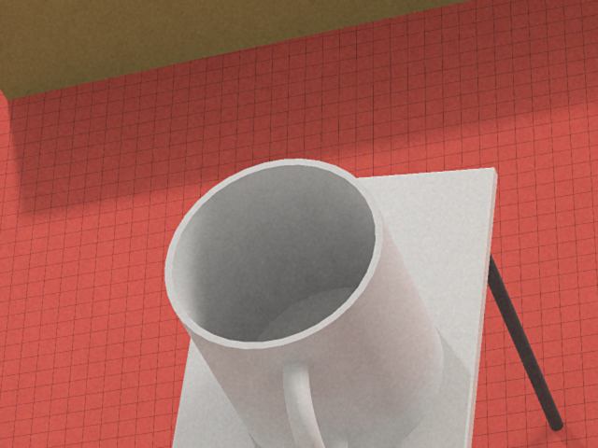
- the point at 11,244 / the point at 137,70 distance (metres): 0.126
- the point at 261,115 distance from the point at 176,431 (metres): 0.37
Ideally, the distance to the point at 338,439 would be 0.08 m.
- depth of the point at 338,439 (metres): 1.066
